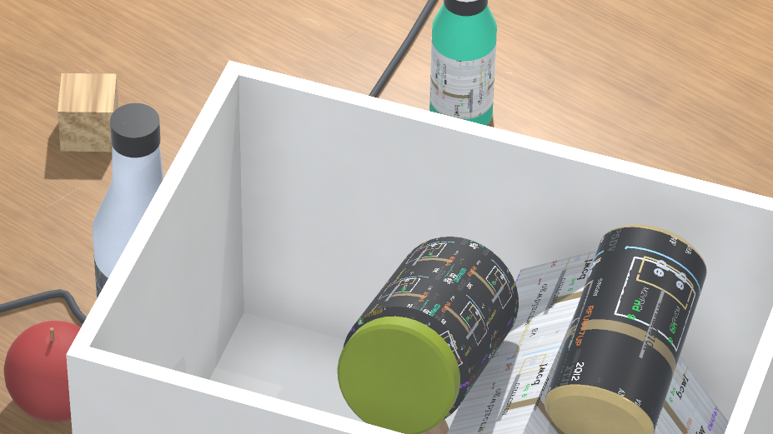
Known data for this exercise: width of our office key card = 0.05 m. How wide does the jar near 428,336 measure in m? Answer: ~0.08 m.
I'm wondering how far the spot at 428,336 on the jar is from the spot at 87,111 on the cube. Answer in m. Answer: ~0.49 m.
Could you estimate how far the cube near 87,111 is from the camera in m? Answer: ~2.44 m.
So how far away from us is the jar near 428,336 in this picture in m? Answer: ~2.03 m.
